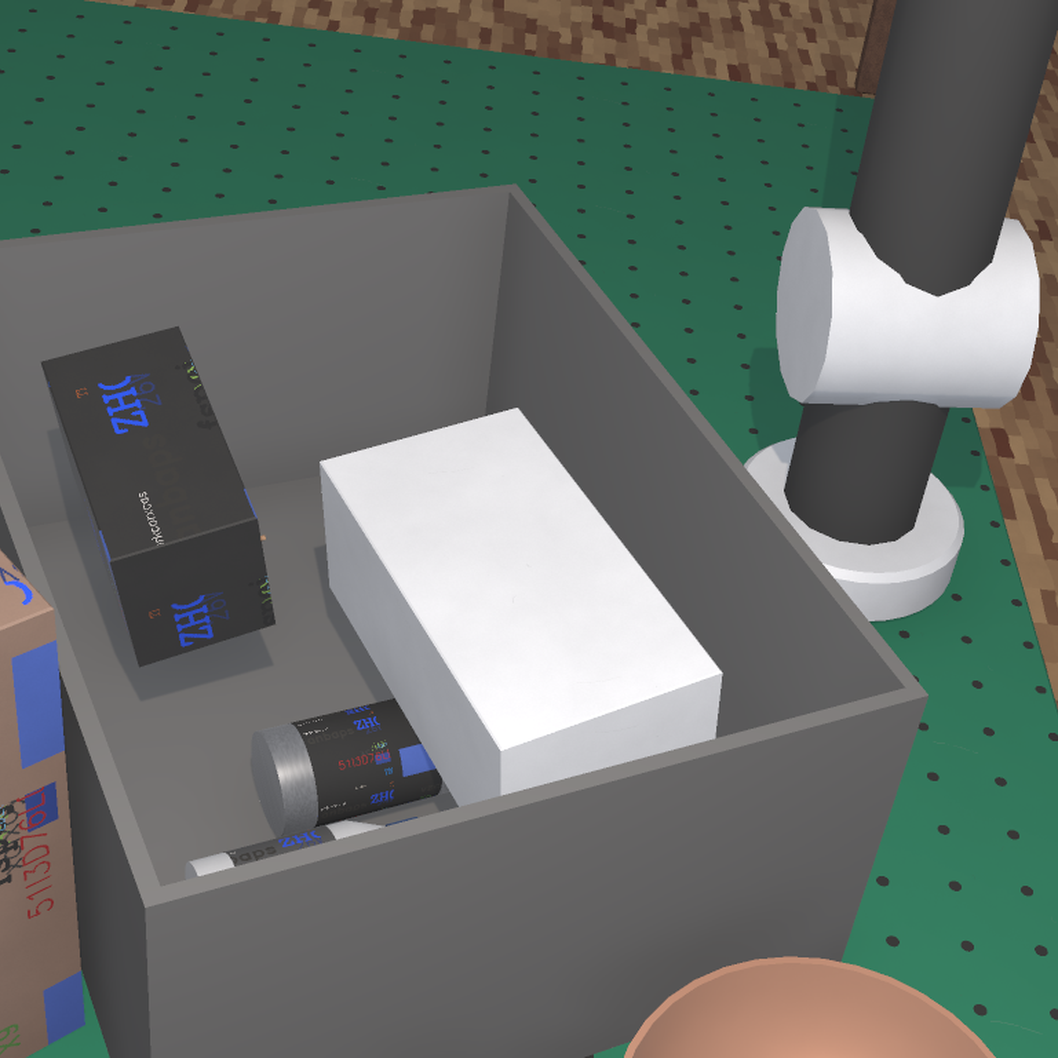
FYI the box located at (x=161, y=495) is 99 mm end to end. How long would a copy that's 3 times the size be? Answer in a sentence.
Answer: That would be 297 mm.
